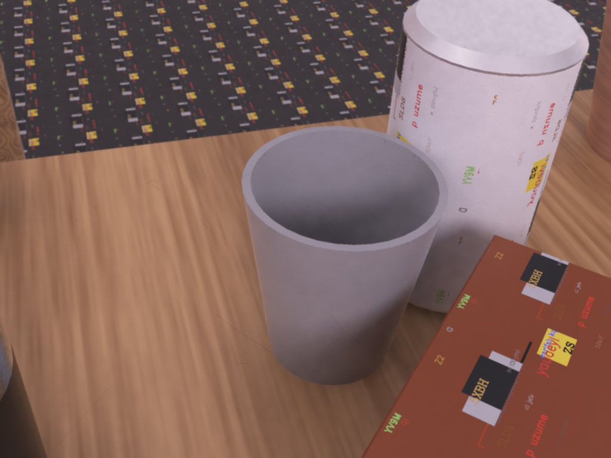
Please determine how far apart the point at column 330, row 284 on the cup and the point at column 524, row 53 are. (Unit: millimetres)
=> 100
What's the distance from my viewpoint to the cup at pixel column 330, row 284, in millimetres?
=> 243
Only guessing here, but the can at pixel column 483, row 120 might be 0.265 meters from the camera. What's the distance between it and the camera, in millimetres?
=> 255
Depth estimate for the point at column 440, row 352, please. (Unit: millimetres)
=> 217
